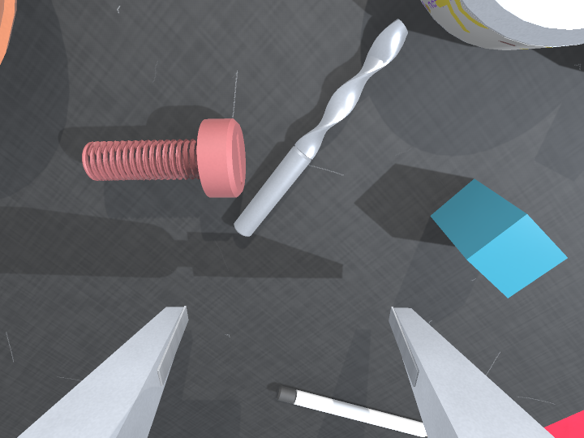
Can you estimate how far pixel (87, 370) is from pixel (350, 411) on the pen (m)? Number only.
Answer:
0.166
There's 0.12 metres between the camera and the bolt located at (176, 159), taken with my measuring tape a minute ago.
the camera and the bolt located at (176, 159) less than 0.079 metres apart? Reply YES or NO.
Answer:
NO
